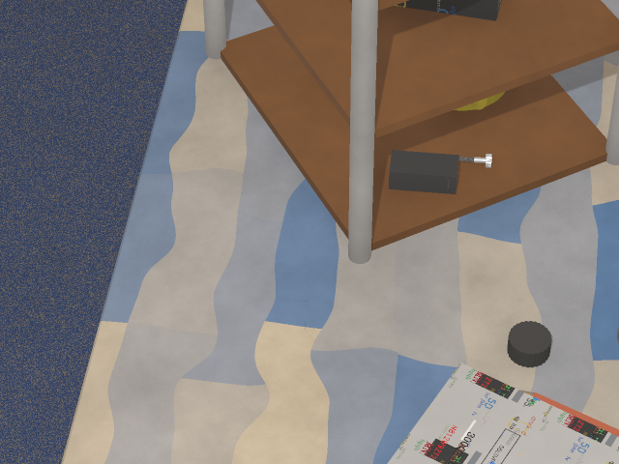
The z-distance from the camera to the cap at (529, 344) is 1.52 m.
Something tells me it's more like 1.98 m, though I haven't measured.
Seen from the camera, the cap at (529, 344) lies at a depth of 1.52 m.
